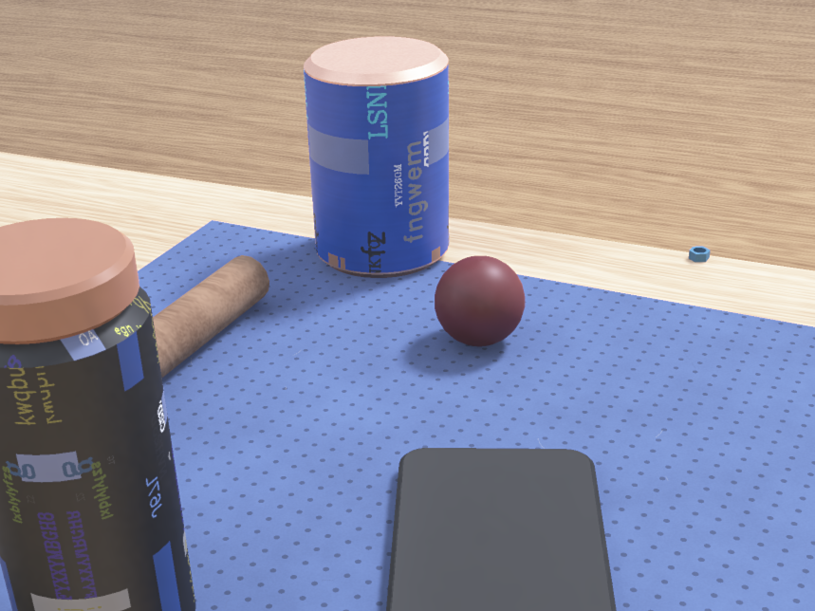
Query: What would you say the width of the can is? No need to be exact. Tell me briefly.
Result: The true width of the can is 0.07 m.
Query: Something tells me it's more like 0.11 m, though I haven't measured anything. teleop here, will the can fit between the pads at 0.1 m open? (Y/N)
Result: Y
